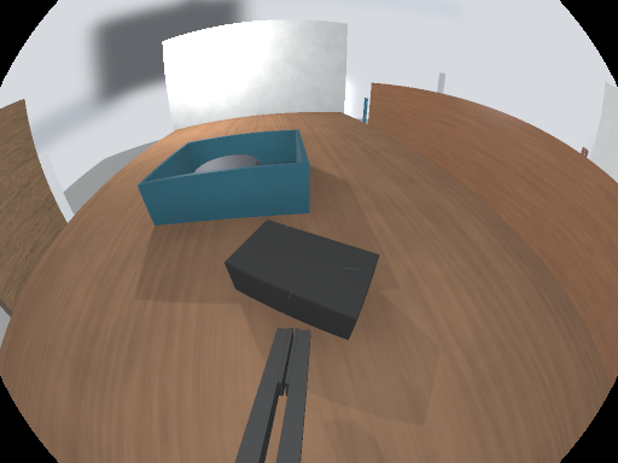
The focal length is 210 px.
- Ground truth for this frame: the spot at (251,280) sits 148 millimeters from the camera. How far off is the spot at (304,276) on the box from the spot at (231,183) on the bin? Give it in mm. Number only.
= 148
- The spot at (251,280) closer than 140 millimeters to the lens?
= No.
